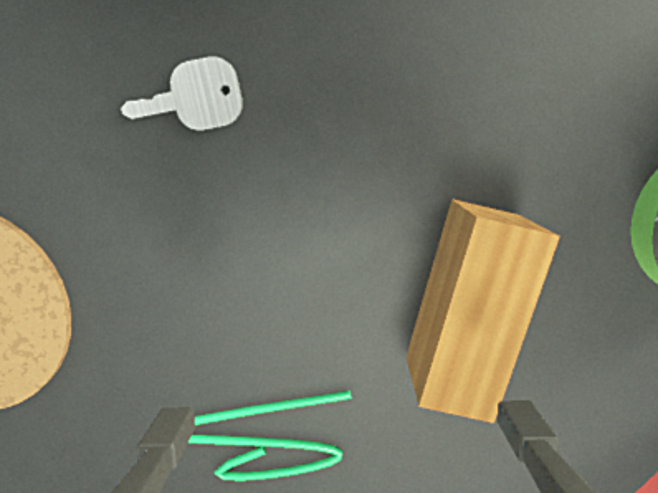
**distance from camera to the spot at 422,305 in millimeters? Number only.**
216

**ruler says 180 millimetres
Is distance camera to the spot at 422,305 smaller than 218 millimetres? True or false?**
true

